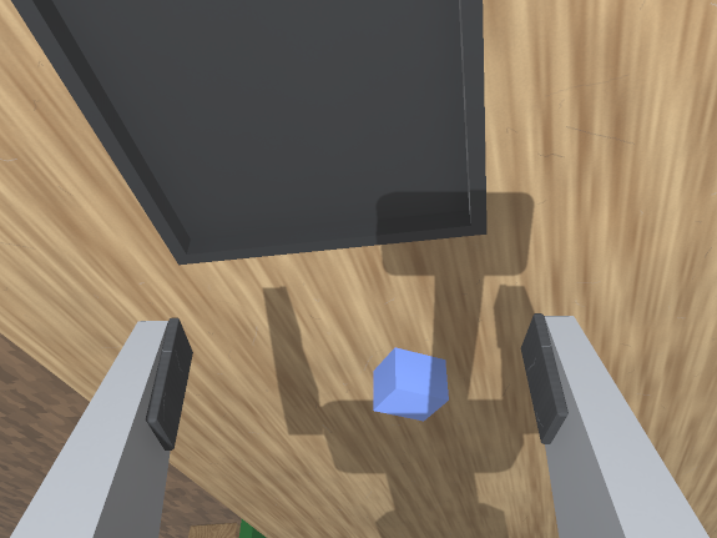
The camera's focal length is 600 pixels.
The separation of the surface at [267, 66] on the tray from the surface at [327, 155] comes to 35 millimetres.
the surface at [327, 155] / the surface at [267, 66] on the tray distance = 35 millimetres.
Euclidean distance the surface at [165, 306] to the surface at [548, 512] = 354 millimetres.
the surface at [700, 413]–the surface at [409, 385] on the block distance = 178 millimetres.
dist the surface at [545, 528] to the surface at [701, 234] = 362 millimetres.
